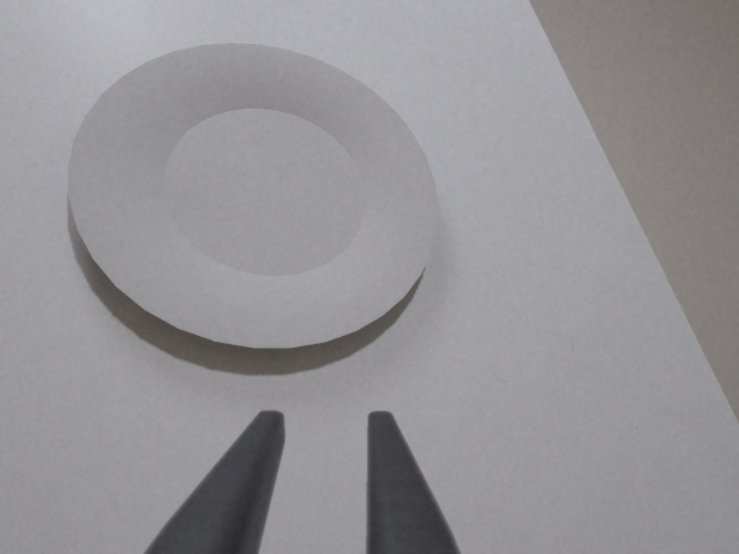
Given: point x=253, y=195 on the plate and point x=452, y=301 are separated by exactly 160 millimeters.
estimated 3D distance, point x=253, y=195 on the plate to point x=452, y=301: 160 millimeters.
